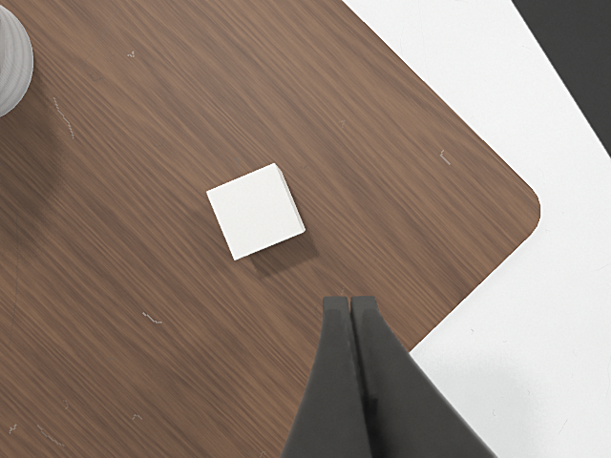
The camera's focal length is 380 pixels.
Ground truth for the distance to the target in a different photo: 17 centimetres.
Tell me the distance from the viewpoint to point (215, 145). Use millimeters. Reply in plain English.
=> The range from the camera to point (215, 145) is 166 mm.
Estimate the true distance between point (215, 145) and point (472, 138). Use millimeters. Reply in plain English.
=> The 3D distance between point (215, 145) and point (472, 138) comes to 109 mm.
